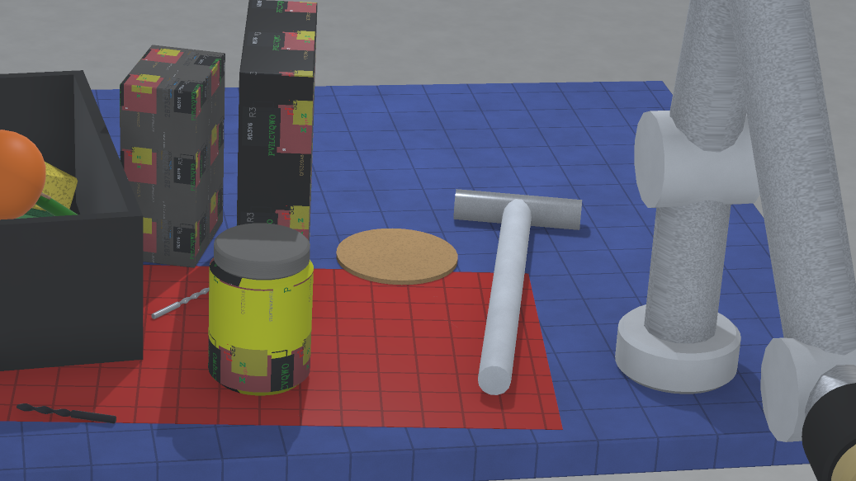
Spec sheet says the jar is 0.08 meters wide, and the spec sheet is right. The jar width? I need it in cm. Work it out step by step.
Real span = 8.0 cm (given)
Answer: 8.0 cm
